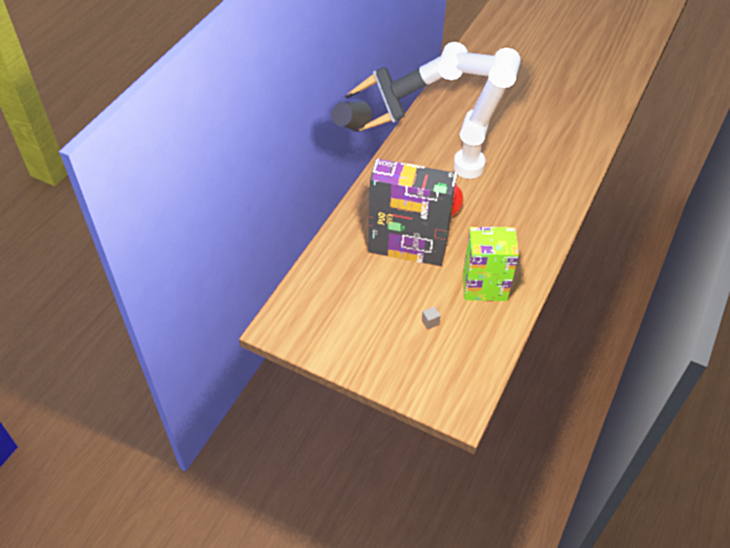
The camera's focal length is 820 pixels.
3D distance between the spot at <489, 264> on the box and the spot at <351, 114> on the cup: 0.5 m
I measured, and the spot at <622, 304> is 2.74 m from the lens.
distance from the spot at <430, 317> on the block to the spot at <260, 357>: 1.08 m
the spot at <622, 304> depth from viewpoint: 2.74 m
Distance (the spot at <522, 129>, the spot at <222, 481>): 1.27 m
